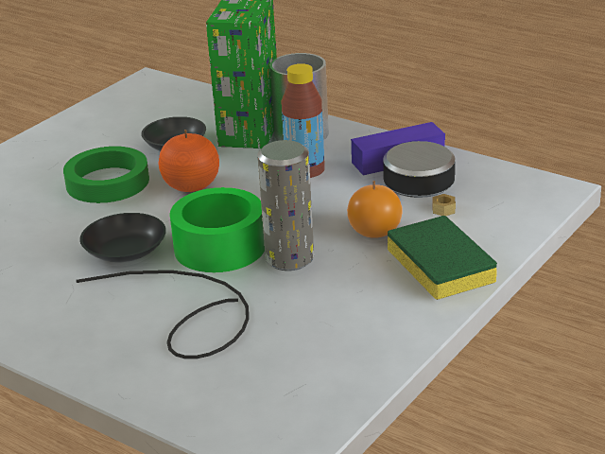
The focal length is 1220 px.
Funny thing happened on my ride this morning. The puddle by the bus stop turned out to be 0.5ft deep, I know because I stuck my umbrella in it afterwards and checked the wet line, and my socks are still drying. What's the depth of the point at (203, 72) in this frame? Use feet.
11.5ft.
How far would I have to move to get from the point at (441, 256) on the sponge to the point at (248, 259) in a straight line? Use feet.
0.7ft.
